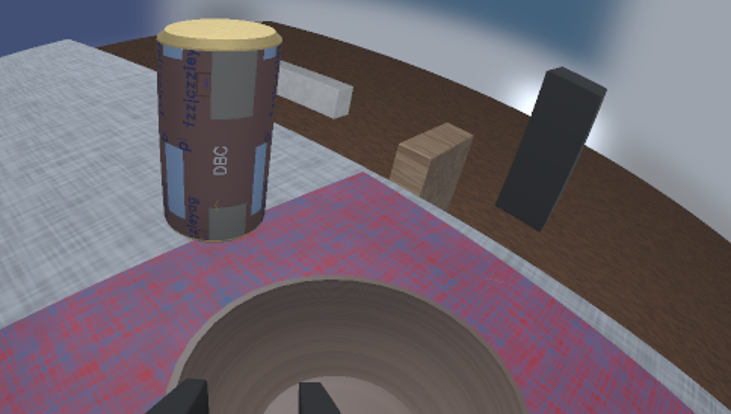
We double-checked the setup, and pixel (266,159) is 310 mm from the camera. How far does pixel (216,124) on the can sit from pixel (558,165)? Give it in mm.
Approximately 2845 mm.
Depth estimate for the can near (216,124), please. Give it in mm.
Approximately 260 mm.
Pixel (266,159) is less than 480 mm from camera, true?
Yes.
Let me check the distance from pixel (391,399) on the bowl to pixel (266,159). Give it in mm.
Approximately 187 mm.
